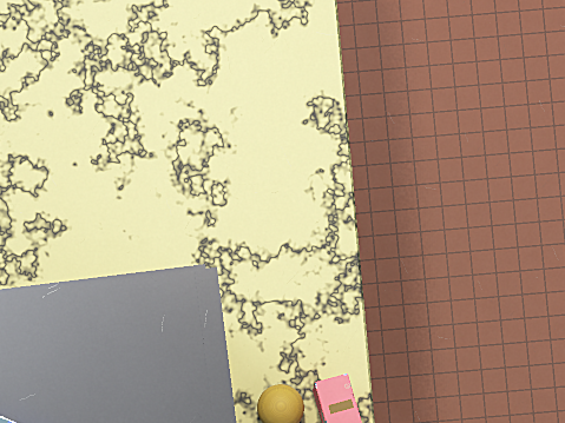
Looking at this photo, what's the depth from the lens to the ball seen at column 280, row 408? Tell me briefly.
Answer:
Somewhere near 3.67 m.
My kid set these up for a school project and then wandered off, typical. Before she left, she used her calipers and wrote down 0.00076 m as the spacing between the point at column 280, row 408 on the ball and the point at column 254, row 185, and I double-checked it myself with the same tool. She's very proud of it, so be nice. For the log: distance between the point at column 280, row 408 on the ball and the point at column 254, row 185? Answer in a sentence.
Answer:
I think there's been a mix-up: it looks like 0.2 m, not 0.00076 m.
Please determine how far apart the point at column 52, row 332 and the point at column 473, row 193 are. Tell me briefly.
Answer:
roughly 1.34 m
